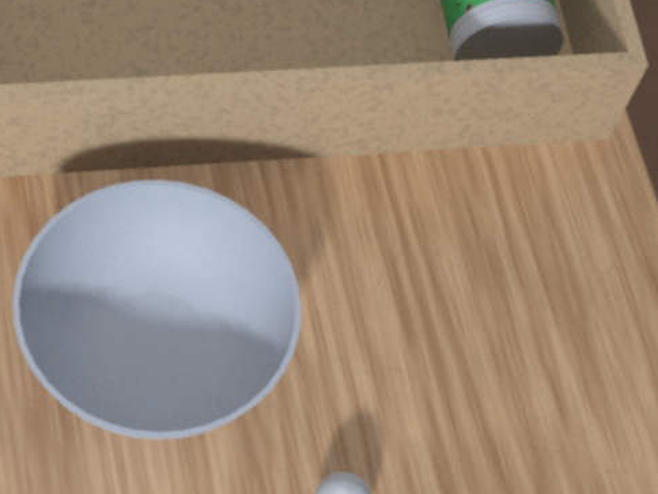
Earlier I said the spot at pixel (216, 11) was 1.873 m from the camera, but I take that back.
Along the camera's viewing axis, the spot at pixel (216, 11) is 0.98 m out.
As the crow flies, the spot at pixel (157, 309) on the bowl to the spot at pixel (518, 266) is 0.201 m.
